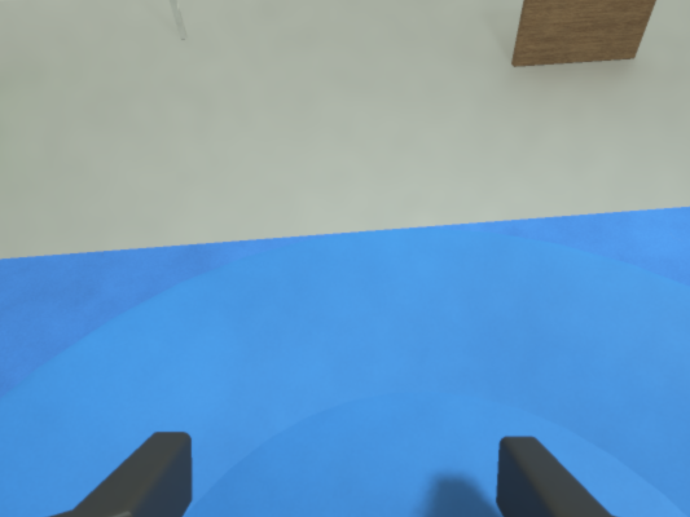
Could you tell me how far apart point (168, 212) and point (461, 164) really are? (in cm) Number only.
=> 100
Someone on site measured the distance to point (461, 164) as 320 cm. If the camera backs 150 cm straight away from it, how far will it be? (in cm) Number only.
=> 470
